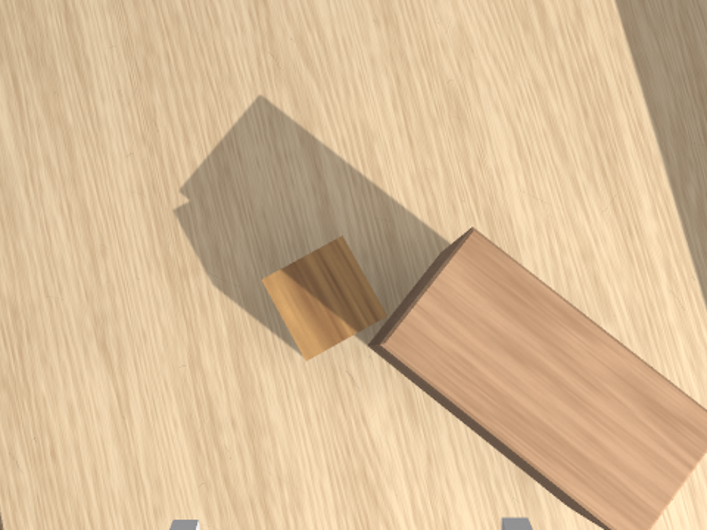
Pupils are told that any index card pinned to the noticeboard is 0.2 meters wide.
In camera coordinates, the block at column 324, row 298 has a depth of 0.338 meters.
